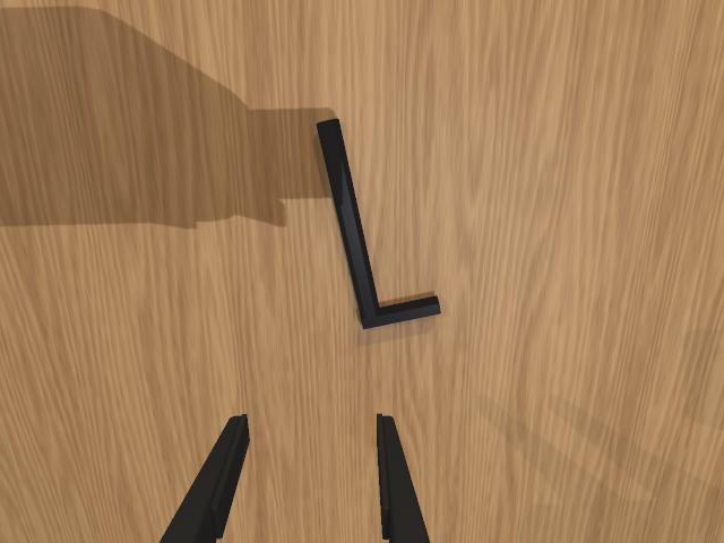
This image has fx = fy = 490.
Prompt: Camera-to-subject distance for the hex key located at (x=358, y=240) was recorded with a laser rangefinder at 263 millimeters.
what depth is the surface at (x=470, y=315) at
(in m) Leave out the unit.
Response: 0.292

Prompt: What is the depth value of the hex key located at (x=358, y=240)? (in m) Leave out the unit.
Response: 0.263

